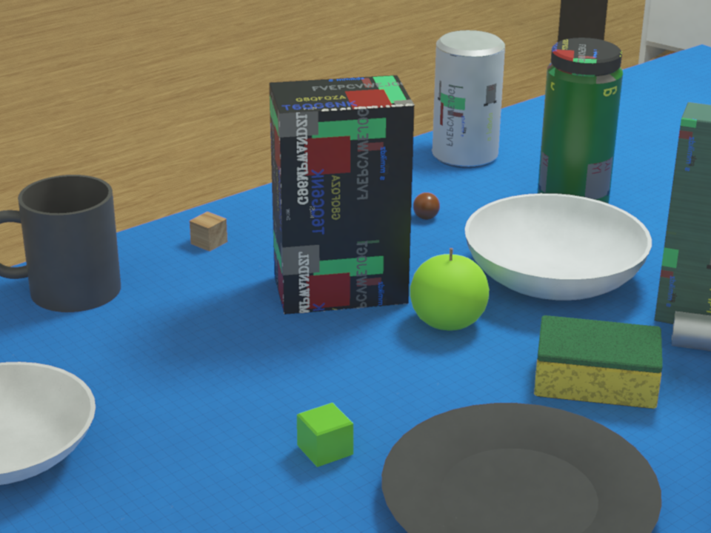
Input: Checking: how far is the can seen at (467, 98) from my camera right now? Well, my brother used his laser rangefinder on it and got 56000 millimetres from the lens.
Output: That 56000 millimetres doesn't fit this picture. I'd estimate 1278 millimetres.
